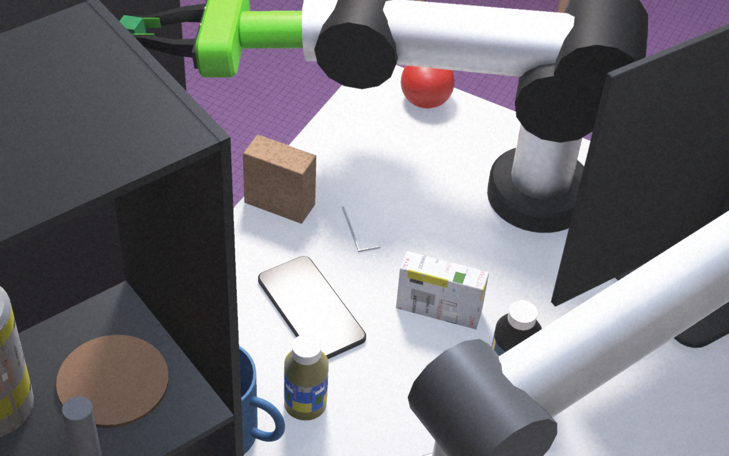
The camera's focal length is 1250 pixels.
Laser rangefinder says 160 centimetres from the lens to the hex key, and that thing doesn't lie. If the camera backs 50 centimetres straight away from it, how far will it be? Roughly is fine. 210 centimetres
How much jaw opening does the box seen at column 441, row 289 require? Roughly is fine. 10 centimetres
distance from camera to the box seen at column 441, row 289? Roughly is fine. 148 centimetres
